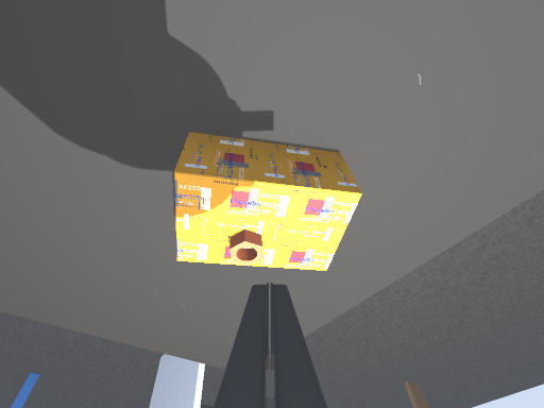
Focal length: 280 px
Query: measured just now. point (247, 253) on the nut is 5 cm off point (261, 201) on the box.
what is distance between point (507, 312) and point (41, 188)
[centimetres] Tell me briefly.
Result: Straight line: 265 cm.
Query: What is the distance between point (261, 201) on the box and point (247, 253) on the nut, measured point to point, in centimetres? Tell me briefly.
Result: 5 cm, as you mentioned.
